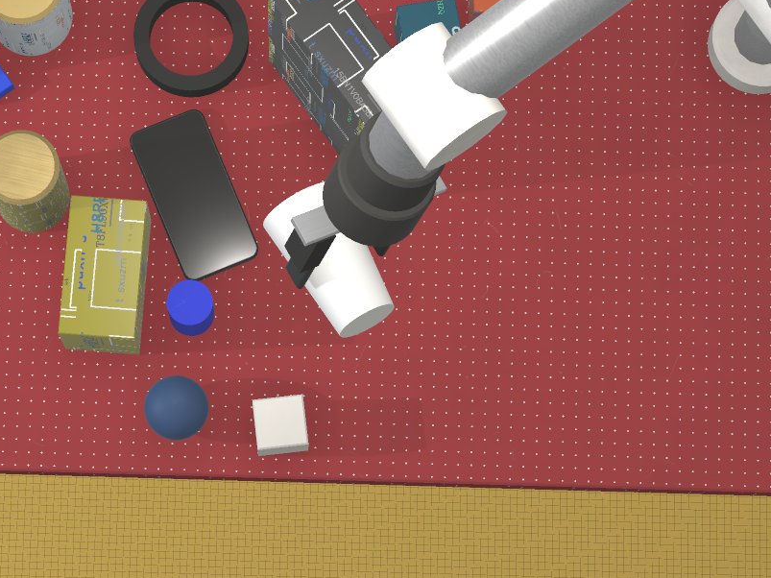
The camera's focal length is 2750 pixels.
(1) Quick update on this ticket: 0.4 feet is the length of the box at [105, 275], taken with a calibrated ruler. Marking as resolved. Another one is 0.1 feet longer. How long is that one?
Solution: 0.5 feet
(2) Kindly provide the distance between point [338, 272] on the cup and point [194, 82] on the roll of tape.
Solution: 1.3 feet
